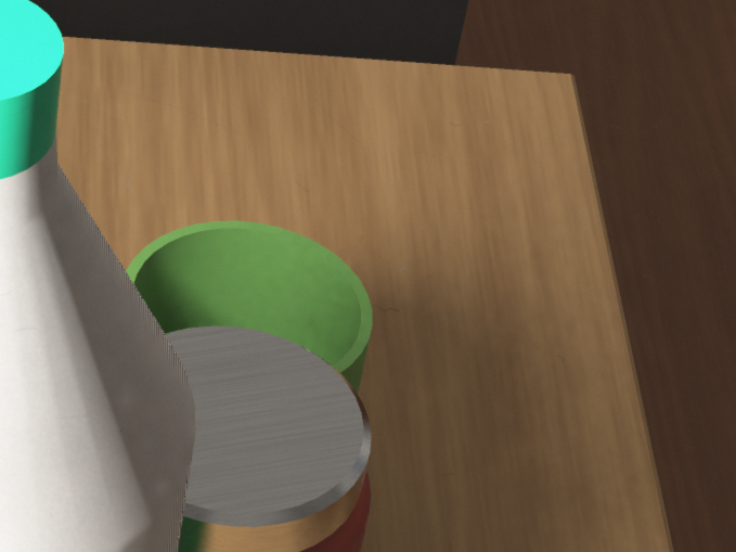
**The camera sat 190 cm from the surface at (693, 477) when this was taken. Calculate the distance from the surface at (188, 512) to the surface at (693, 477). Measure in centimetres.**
Around 132.8 cm.

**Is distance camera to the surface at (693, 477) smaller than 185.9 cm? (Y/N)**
N.

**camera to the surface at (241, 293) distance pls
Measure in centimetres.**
Around 78.1 cm.

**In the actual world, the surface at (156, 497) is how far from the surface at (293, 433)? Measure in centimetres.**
Around 14.1 cm.

